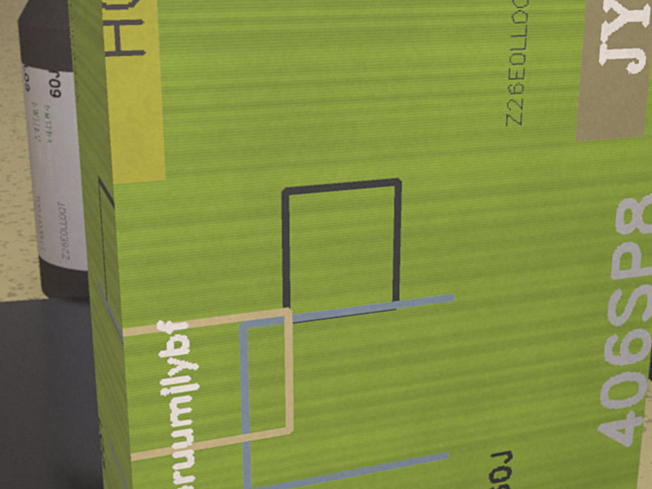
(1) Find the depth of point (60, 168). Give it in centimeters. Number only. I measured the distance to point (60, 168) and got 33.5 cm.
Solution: 33.5
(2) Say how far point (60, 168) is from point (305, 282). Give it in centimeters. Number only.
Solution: 20.9
